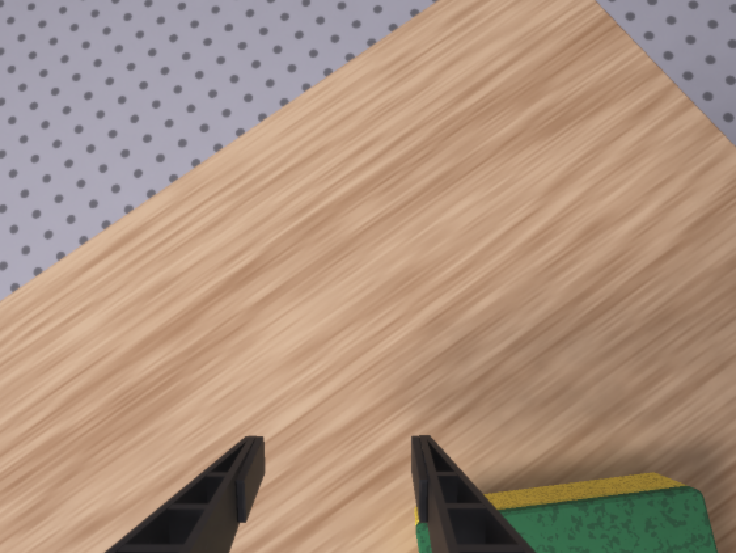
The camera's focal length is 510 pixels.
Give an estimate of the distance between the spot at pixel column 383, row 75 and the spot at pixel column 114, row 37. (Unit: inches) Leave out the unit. 43.8
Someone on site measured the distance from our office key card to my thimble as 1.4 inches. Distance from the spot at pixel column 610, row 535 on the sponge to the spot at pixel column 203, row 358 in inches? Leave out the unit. 6.7
